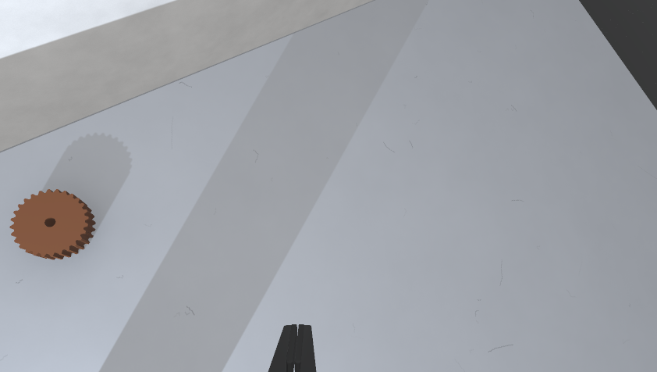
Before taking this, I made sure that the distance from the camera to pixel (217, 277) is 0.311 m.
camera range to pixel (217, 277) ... 0.311 m
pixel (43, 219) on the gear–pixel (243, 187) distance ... 0.134 m
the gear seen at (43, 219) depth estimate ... 0.272 m
